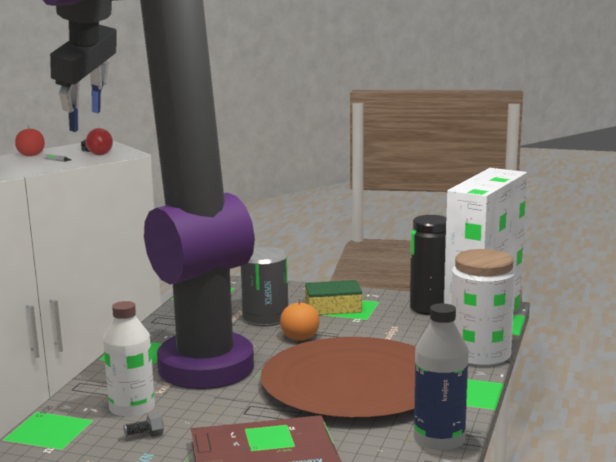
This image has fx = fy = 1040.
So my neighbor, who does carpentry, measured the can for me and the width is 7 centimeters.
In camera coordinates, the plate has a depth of 142 centimeters.
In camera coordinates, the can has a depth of 159 centimeters.
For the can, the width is 7 centimeters.
